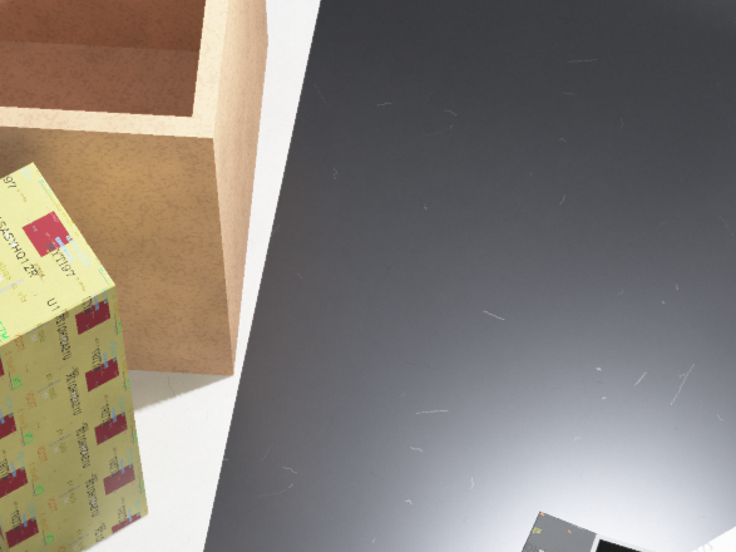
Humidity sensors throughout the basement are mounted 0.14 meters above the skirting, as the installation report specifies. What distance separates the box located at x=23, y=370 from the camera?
1.37 meters.
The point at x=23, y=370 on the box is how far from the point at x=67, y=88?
0.33 meters.
